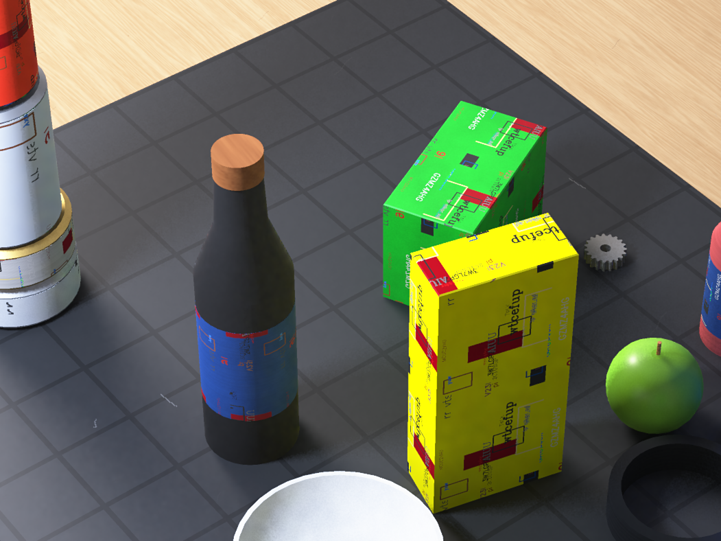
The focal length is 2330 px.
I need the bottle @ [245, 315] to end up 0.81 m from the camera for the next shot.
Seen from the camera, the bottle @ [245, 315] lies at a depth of 1.37 m.
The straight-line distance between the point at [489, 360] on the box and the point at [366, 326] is 0.21 m.
